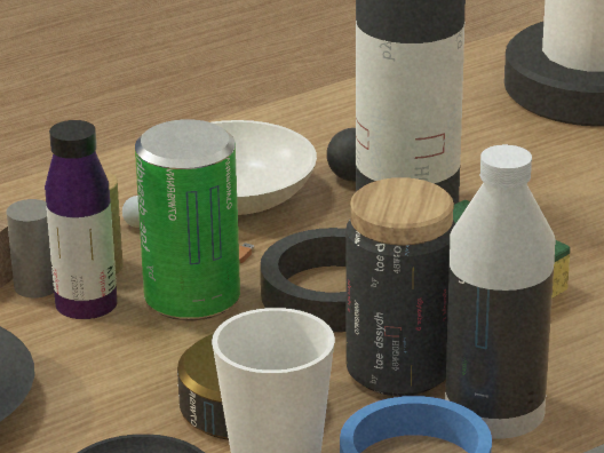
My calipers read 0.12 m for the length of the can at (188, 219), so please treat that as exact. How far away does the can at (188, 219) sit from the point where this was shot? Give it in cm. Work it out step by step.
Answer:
Actual size = 12.0 cm (given)
Endpoints: (184, 120), (192, 319)
Size in the image = sqrt((192 - 184)^2 + (319 - 120)^2) = 199 px
Focal length: about 2150 px
Distance = focal length * actual size / size in the image = 2150 * 12.0 / 199 = 129.6 cm
